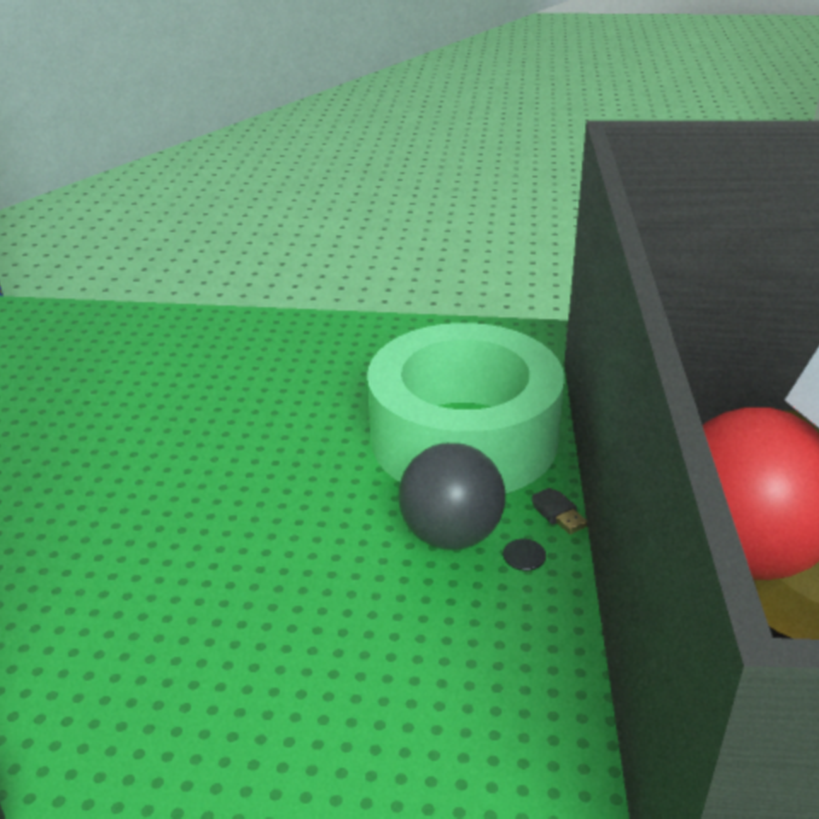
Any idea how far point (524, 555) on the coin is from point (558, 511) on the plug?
around 3.6 cm
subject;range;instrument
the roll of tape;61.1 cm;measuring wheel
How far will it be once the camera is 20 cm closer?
41.1 cm
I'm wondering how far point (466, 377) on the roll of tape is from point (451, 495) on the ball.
around 15.1 cm
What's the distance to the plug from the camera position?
around 52.3 cm
